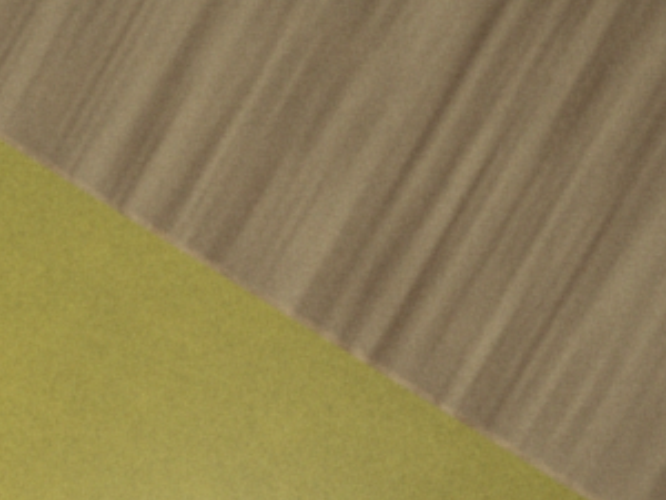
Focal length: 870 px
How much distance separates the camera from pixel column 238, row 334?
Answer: 94 cm
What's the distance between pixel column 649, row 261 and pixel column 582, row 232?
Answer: 1.7 cm
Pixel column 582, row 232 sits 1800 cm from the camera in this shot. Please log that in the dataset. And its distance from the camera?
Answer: About 20.9 cm, going by the photo. Is 1800 cm a typo?
